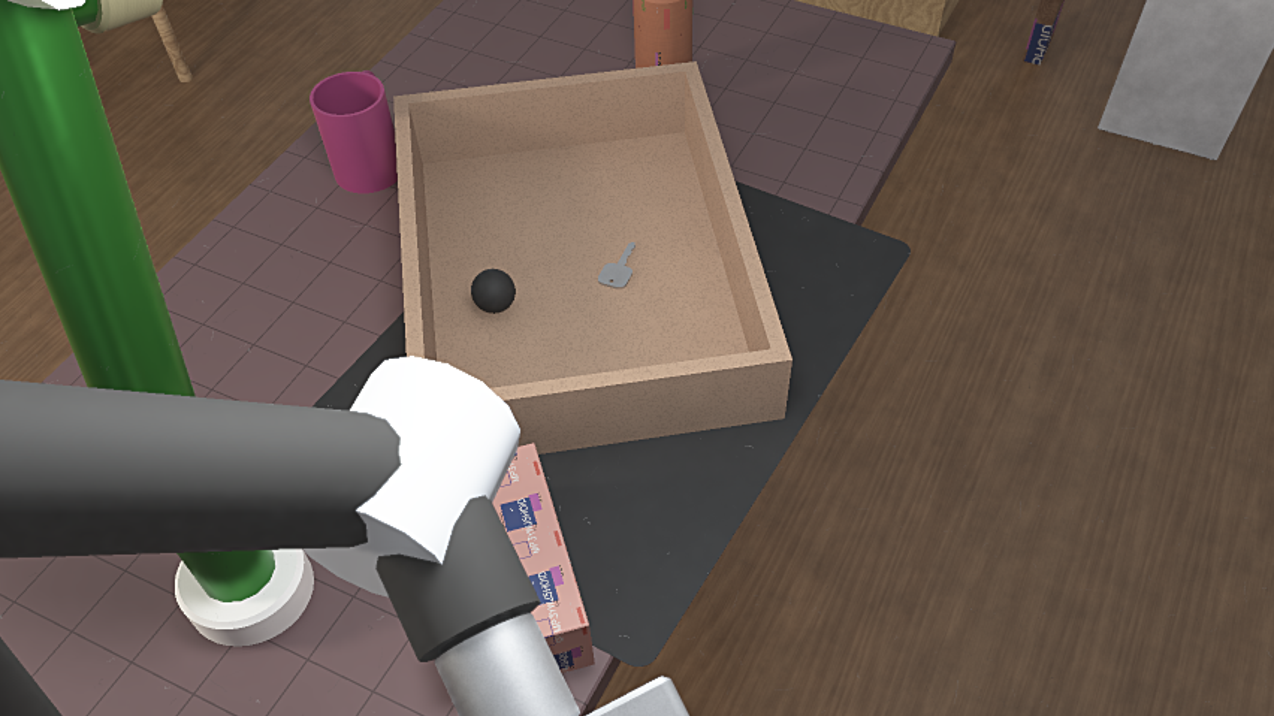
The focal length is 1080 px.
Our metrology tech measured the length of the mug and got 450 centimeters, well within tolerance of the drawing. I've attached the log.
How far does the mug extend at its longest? It looks closer to 11.5 centimeters, so I'd double-check that 450 centimeters.
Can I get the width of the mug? Roughly 6.7 centimeters
